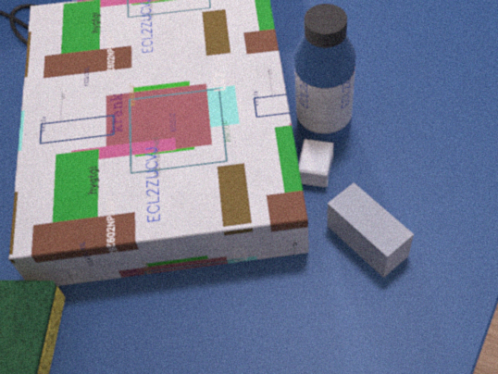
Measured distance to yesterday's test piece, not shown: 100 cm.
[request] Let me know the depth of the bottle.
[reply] 50.2 cm
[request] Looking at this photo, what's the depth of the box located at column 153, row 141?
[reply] 51.6 cm
